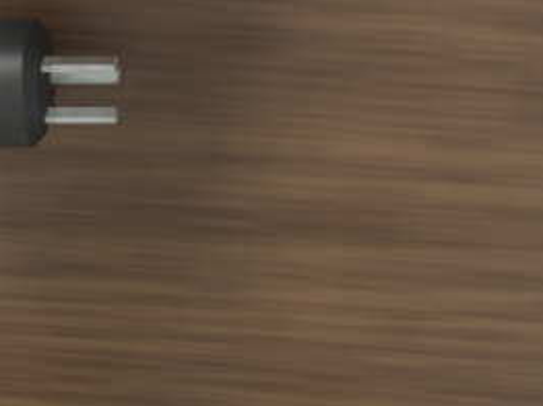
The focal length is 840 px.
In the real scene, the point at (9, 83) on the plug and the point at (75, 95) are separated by 4 cm, point to point.
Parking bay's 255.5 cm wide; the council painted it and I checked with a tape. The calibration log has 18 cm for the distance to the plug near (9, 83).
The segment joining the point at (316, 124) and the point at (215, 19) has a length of 4 cm.
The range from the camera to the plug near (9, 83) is 18 cm.
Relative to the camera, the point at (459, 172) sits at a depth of 24.1 cm.
